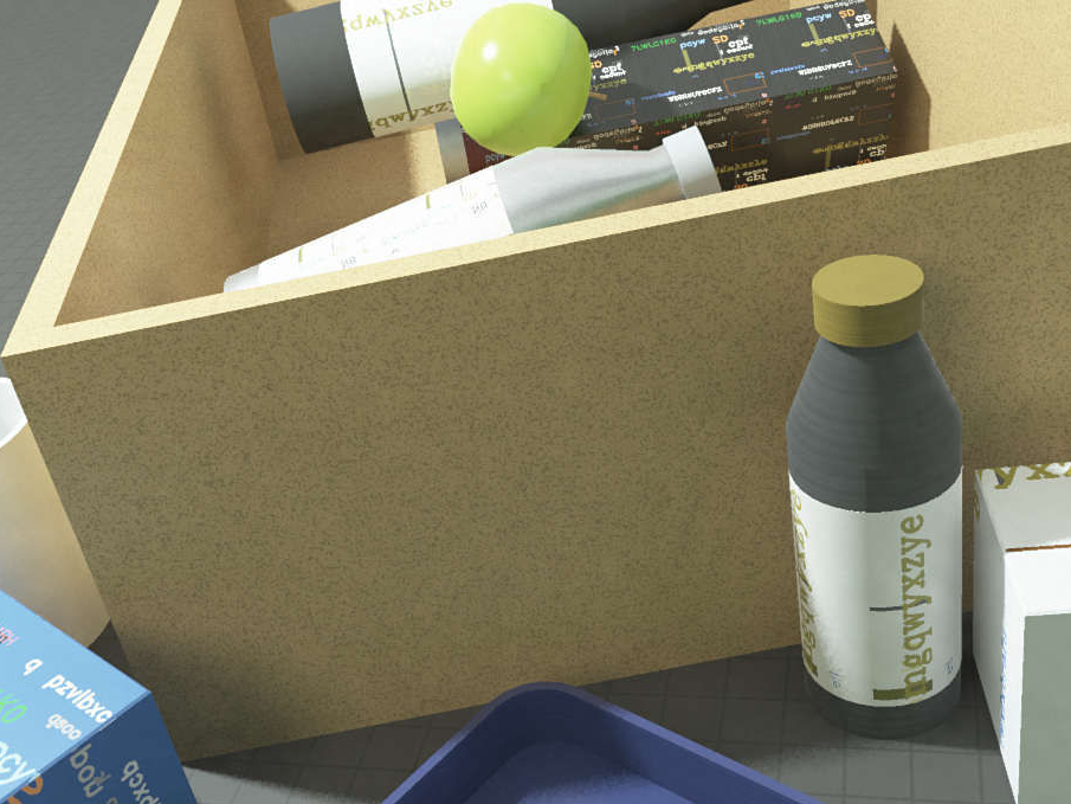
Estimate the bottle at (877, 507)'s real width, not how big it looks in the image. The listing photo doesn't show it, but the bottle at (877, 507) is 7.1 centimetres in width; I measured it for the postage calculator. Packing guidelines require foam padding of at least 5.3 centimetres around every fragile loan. 7.1 centimetres wide.
